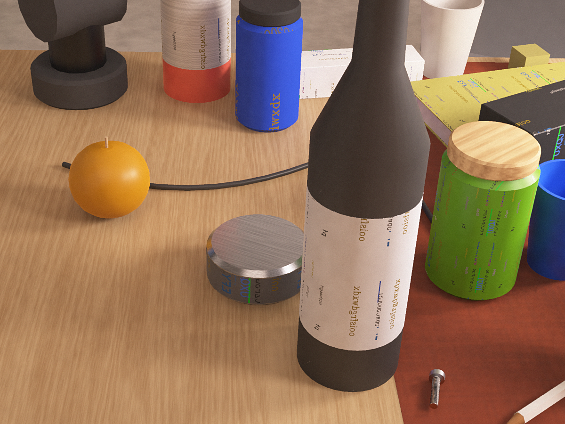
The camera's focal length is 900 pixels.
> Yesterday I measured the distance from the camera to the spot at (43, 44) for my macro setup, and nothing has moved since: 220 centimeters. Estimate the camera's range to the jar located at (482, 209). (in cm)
52.6 centimeters from the camera.
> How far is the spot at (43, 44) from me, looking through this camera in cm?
The depth is 220 centimeters.
